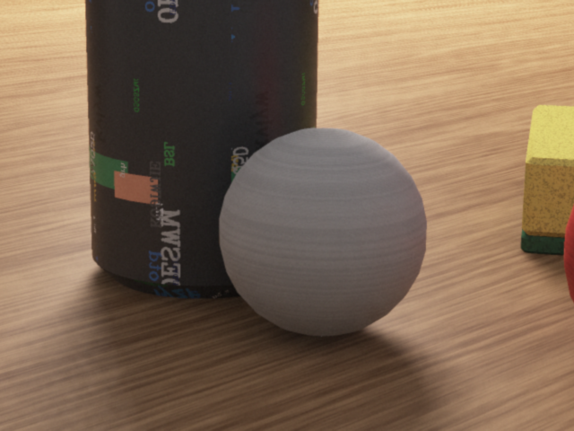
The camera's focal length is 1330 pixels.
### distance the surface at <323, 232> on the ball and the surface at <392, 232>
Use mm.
19

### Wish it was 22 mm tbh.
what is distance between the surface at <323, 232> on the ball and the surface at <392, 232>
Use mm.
19

